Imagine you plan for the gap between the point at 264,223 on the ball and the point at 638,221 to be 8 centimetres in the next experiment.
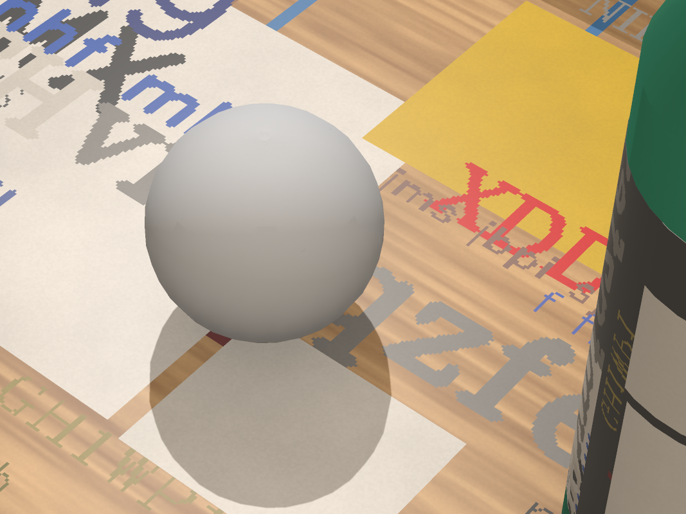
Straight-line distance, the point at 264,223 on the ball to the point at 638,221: 10 centimetres.
